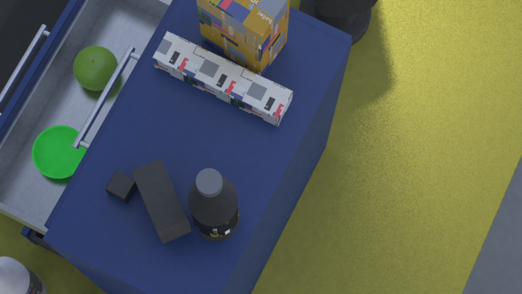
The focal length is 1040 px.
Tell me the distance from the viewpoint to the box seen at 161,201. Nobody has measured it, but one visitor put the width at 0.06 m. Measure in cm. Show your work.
Real size ≈ 4.1 cm
Edges: (146, 207), (176, 194)
Size in pixels = √((176 − 146)² + (207 − 194)²) = 33 px
Depth = focal length × real size ÷ size in pixels = 1040 × 4.1 ÷ 33 = 129.2 cm
